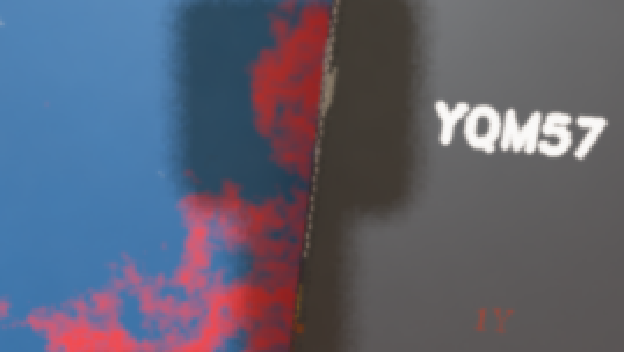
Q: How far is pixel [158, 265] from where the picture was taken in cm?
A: 17.1
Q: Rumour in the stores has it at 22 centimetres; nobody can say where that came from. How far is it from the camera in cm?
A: 17.1
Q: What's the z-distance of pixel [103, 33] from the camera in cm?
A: 16.2
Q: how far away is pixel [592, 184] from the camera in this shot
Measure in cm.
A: 15.7
